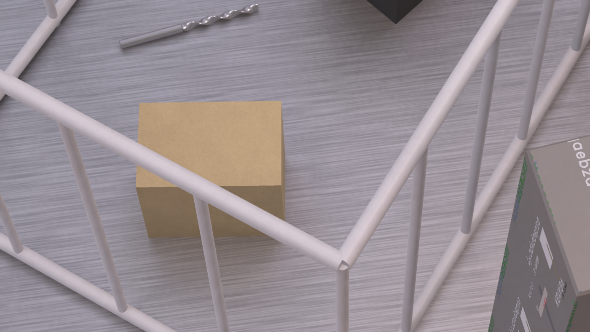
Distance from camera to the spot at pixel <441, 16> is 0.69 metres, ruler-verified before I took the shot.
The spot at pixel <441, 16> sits 0.69 metres from the camera.
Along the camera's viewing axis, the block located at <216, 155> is 0.615 metres out.
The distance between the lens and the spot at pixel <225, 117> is 0.622 metres.
